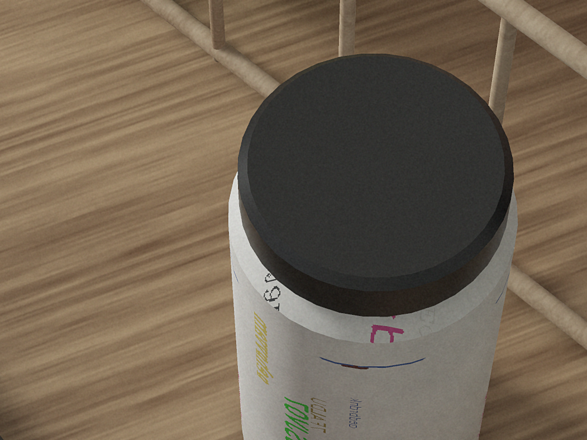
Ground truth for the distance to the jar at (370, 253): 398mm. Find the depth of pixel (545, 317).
535mm
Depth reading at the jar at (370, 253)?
398mm
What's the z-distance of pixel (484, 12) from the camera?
586mm
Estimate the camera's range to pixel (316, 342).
416mm
